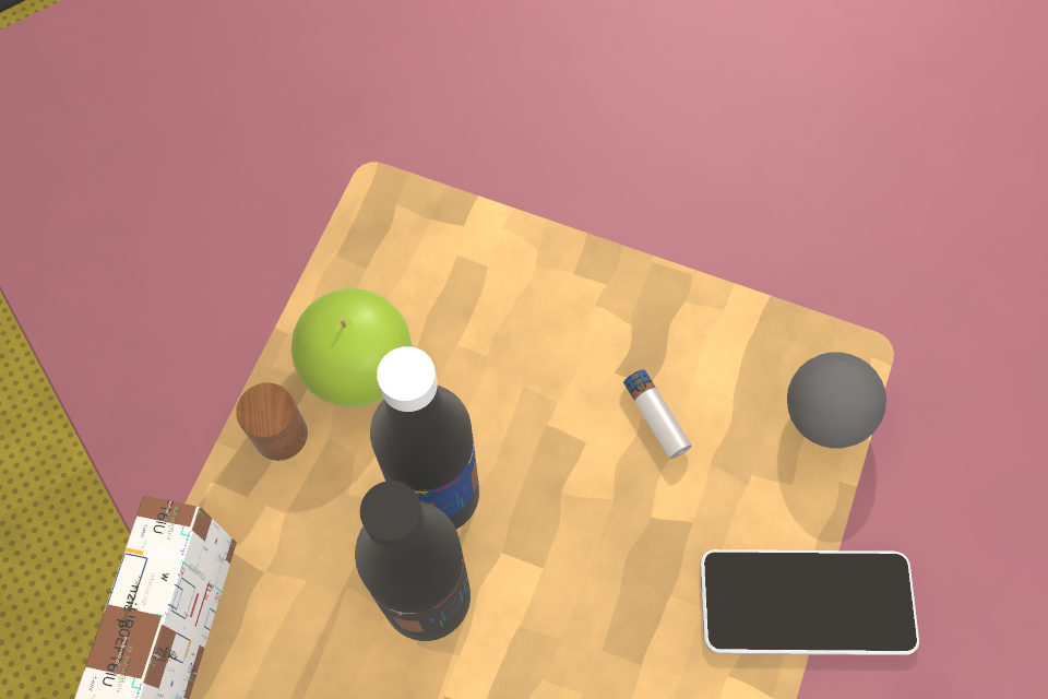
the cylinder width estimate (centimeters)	3.8
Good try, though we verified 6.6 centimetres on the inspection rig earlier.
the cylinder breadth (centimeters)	6.6
